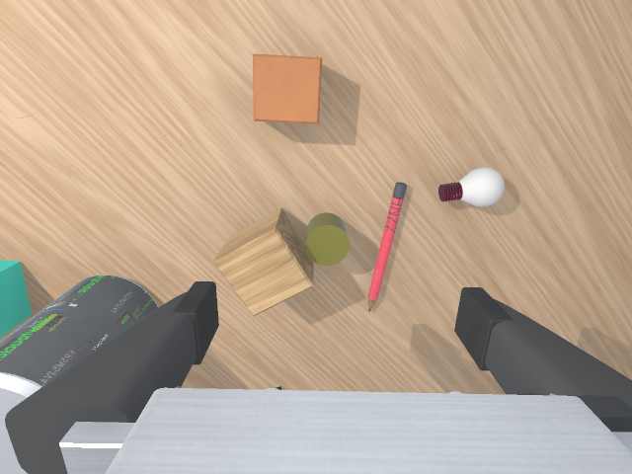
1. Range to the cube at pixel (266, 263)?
approx. 0.211 meters
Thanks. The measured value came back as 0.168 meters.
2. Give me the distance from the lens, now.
0.168 meters
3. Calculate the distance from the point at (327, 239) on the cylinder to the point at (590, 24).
approx. 0.163 meters
